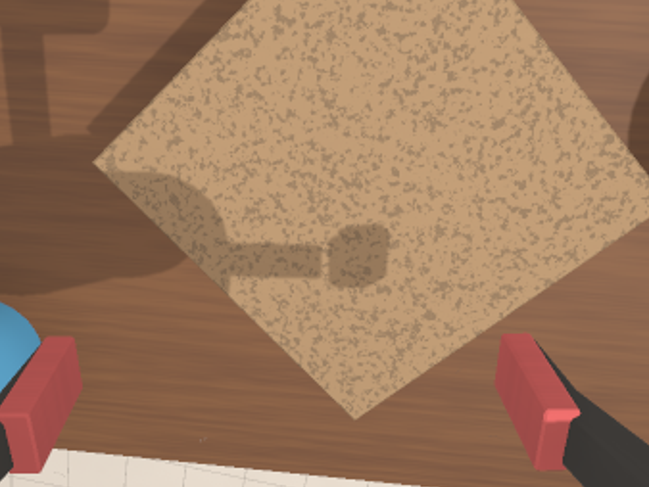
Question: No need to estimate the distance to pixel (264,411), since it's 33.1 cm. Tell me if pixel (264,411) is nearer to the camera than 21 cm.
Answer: No.

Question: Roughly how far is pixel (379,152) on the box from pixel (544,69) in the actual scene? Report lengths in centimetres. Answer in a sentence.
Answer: I get 5.5 cm.

